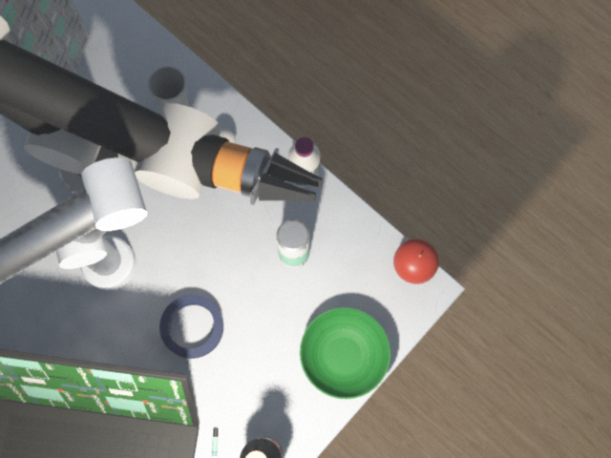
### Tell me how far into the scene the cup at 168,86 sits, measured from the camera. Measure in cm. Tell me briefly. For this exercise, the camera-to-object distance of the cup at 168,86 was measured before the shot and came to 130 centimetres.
The answer is 130 centimetres.

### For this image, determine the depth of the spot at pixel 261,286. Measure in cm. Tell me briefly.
The camera is 123.8 centimetres from the spot at pixel 261,286.

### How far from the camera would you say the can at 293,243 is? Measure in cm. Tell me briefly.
112.1 centimetres.

